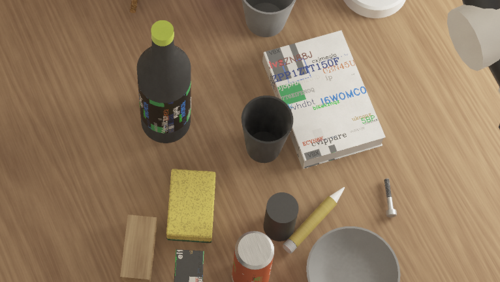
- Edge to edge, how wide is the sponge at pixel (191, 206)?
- Around 7cm, I'd say.
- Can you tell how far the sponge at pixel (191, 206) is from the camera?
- Close to 183cm.
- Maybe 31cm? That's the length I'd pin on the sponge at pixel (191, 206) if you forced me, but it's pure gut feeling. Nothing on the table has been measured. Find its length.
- I'd put the sponge at pixel (191, 206) at 10cm.
